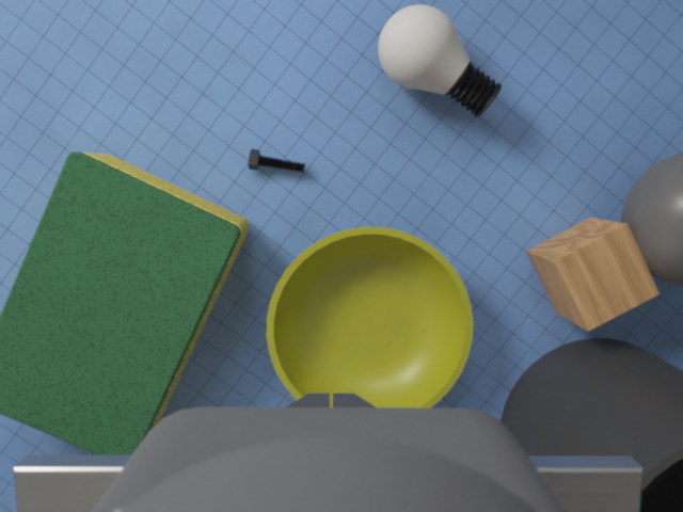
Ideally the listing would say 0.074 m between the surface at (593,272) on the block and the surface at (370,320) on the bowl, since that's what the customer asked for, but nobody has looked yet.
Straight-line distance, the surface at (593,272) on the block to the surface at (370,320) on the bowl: 0.097 m.
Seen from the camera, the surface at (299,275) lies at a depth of 0.257 m.
